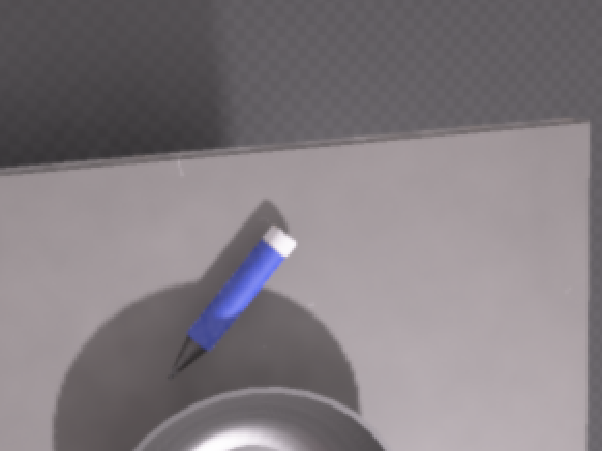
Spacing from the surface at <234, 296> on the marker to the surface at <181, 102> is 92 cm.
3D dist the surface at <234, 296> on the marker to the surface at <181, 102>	92 cm.
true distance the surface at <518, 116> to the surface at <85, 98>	77.2 cm.
